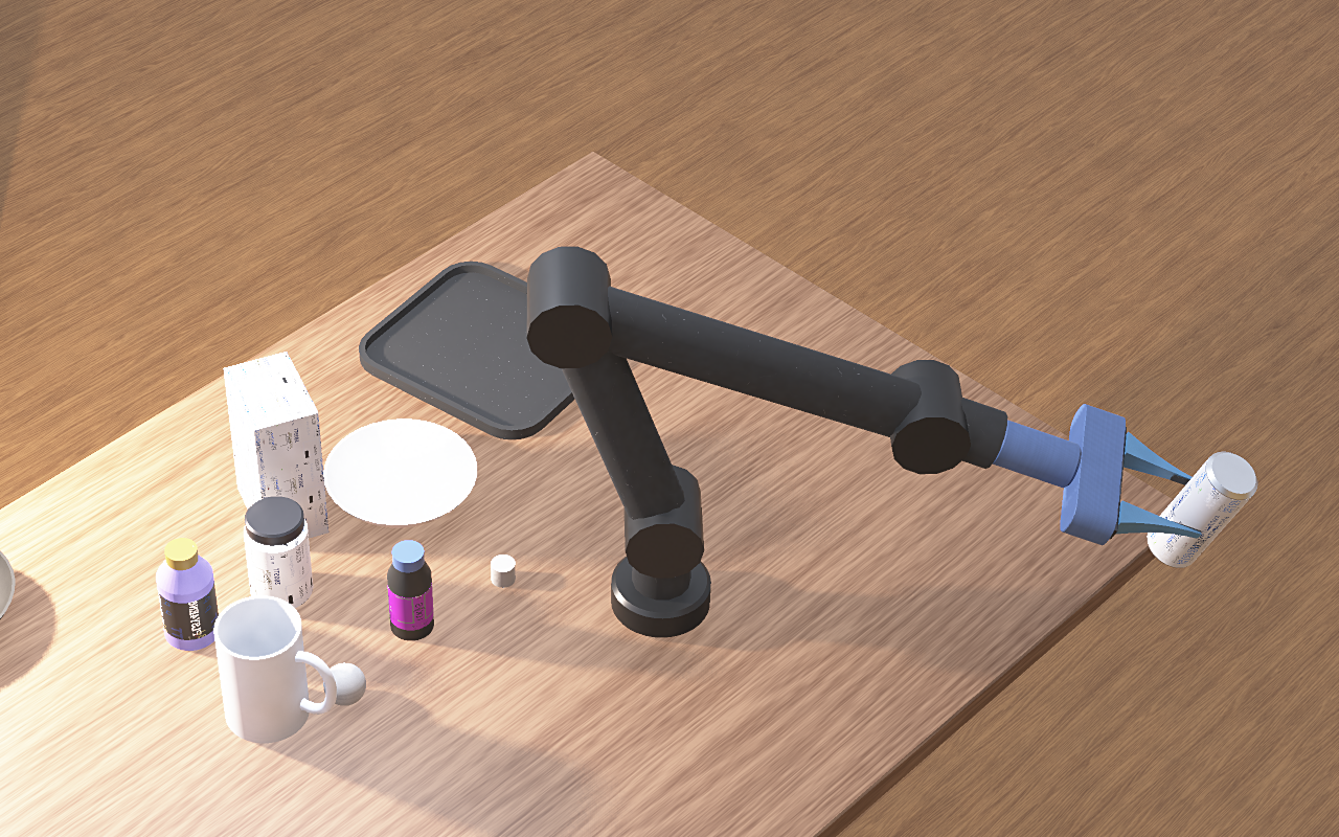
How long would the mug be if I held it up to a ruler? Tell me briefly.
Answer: 0.13 metres or so.
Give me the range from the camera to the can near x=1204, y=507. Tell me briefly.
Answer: Depth: 2.43 metres.
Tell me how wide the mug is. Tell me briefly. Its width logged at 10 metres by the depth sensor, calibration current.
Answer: It looks closer to 0.09 metres, so I'd double-check that 10 metres.
